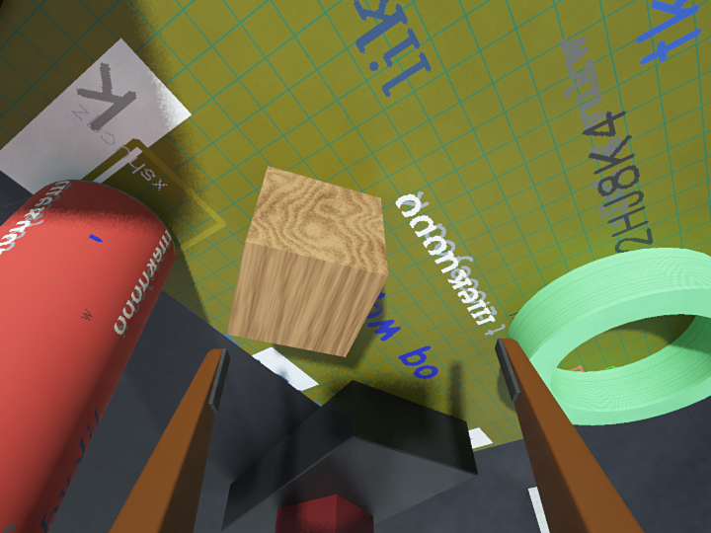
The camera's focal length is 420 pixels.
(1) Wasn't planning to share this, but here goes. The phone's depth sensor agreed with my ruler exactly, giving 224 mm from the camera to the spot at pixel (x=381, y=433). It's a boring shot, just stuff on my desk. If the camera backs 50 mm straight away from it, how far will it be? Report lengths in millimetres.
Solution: 274 mm
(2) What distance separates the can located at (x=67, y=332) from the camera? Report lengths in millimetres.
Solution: About 110 mm
